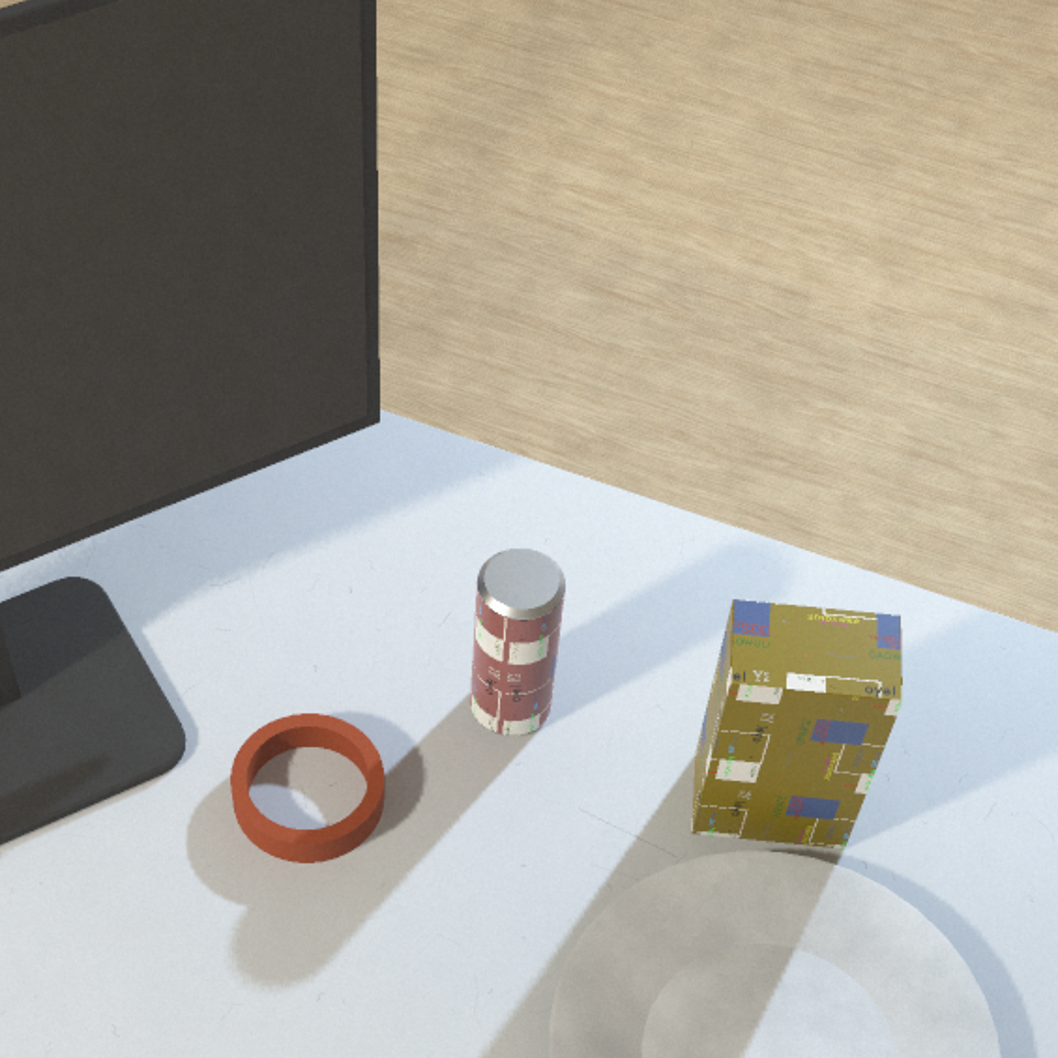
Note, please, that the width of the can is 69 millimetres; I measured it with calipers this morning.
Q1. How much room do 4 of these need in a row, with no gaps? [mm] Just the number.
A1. 276

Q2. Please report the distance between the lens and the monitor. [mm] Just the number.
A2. 1410

